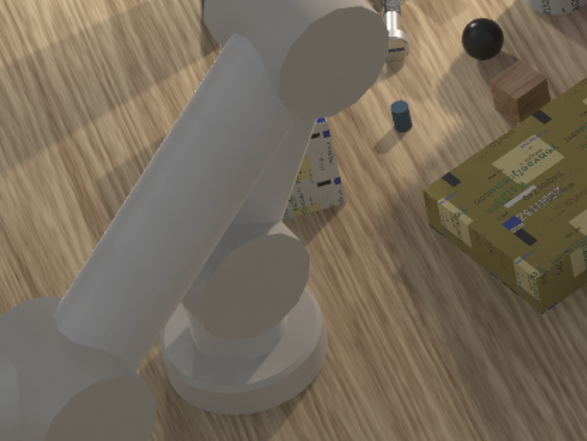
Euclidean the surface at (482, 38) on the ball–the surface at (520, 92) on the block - 0.08 metres
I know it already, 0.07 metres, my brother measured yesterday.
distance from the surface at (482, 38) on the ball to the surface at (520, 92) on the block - 0.07 metres
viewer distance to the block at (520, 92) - 3.39 metres
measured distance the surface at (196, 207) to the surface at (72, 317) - 0.11 metres
